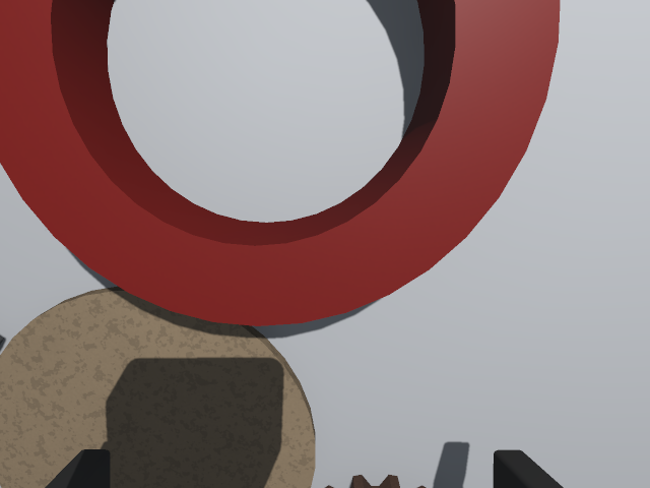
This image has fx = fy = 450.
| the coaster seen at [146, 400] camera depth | 12.3 centimetres |
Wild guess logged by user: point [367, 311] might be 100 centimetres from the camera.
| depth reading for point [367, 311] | 12.3 centimetres |
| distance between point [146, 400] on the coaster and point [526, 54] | 12.4 centimetres |
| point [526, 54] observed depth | 8.5 centimetres |
